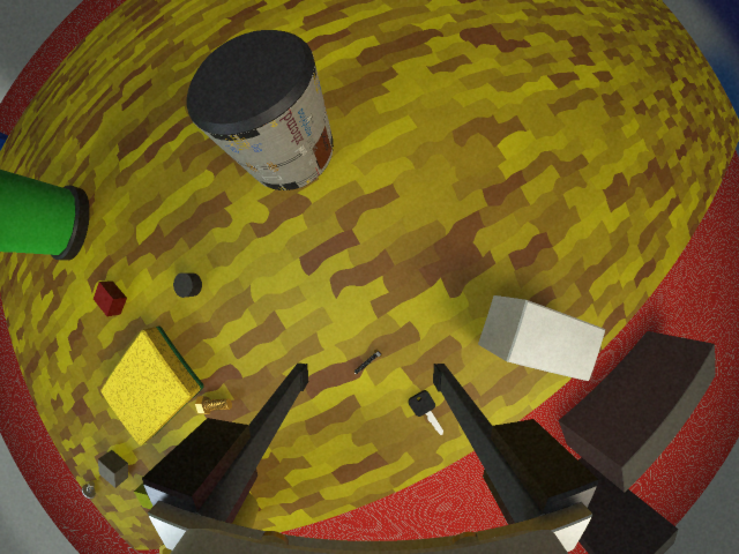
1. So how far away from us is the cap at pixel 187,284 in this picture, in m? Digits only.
0.21
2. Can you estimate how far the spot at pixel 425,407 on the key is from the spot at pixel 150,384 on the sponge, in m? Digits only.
0.241
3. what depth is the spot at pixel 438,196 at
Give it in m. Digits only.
0.229
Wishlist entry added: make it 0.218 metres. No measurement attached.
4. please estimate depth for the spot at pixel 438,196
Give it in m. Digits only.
0.229
